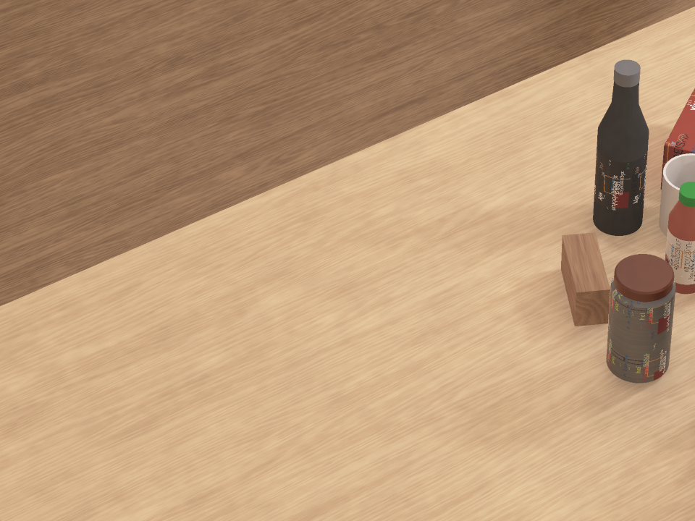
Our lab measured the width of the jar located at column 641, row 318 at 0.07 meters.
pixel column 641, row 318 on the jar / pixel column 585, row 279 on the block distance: 0.14 meters
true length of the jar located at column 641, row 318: 0.15 meters
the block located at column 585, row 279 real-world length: 0.11 meters
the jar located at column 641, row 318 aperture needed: 0.07 meters
